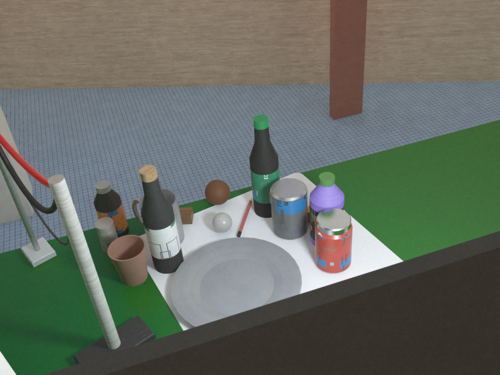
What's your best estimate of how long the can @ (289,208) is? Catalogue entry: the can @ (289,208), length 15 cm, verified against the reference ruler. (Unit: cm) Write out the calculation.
Actual span = 15.0 cm (as stated)
So the length is 15.0 cm.
